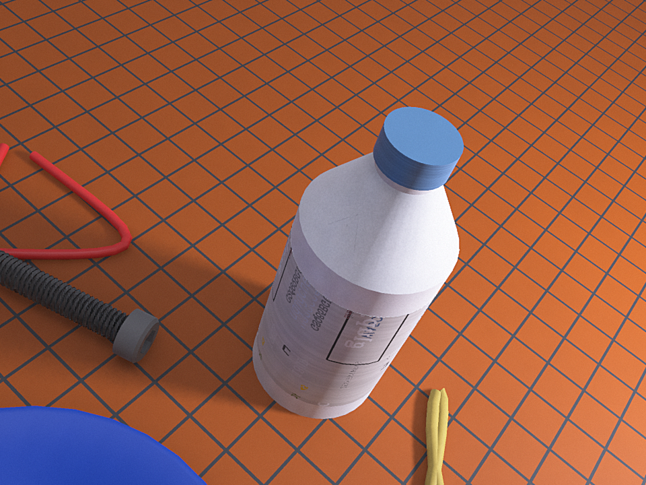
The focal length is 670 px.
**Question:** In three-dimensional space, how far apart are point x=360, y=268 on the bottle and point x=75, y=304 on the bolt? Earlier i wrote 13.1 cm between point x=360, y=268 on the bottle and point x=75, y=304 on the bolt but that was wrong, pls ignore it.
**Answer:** 15.9 cm

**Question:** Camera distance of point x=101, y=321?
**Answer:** 32.8 cm

